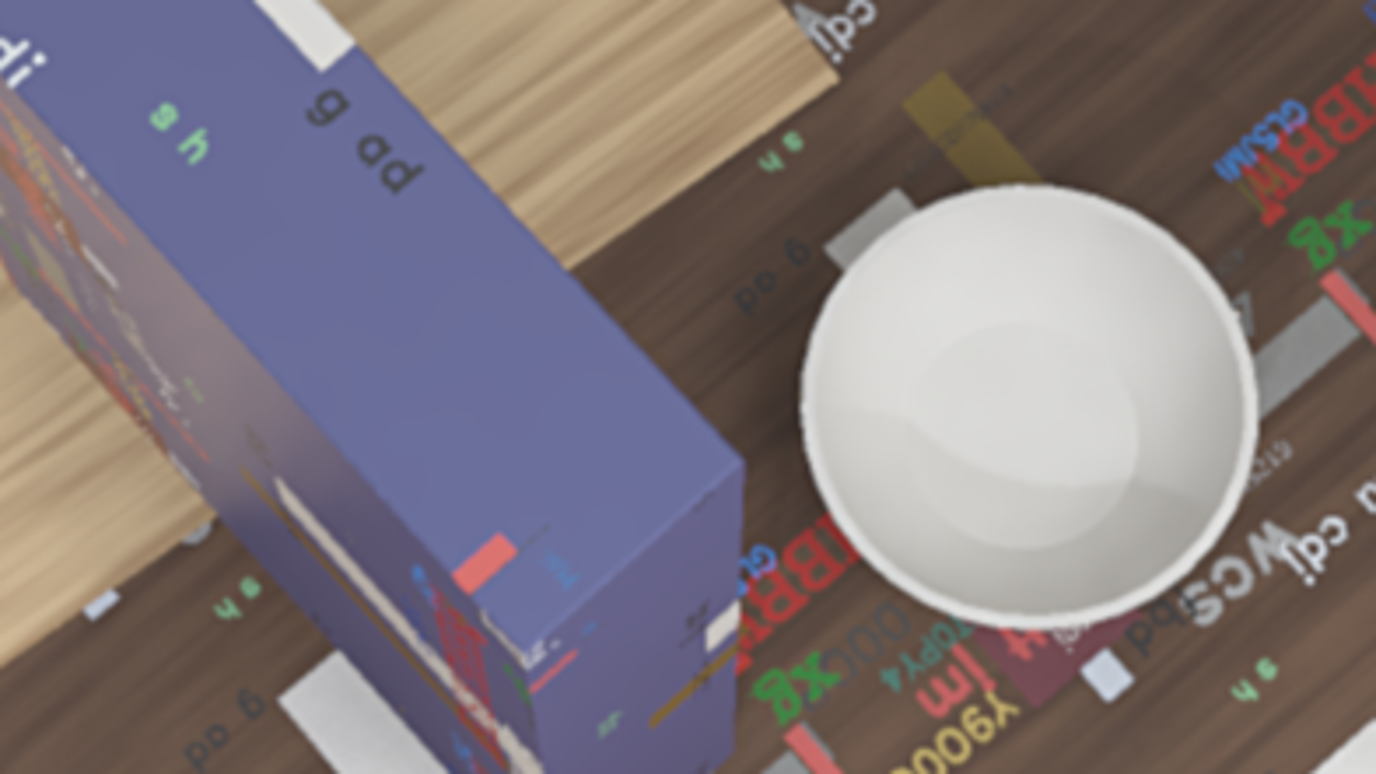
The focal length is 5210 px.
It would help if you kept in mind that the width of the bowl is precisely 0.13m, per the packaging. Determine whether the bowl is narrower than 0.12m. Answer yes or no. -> No.
